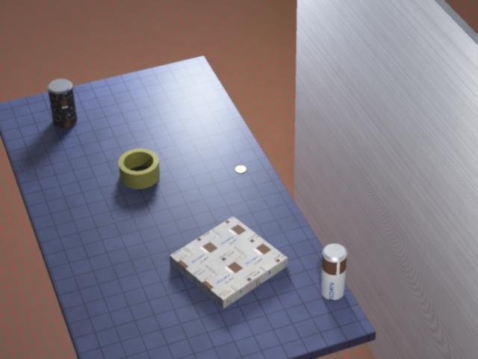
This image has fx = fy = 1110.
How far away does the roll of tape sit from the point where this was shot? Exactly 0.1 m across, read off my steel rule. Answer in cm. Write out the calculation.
Actual size ~ 10.0 cm (from the question)
Edges: (119, 169), (159, 169)
Size in the image = 159 - 119 = 40 px
Depth = focal length * actual size / size in the image = 1110 * 10.0 / 40 = 277.5 cm
